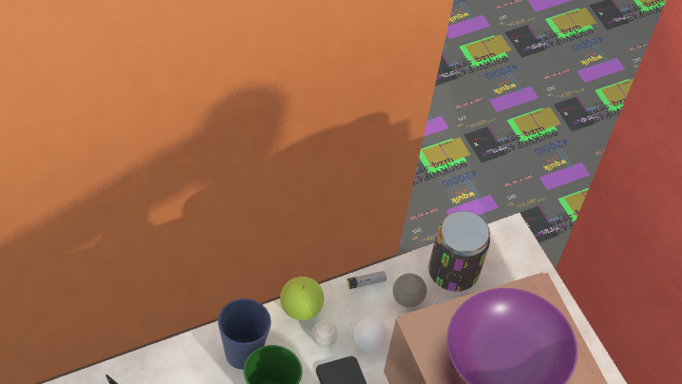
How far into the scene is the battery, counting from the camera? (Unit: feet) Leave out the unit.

7.5

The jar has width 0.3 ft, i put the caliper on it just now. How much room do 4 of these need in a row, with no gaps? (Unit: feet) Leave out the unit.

1.2

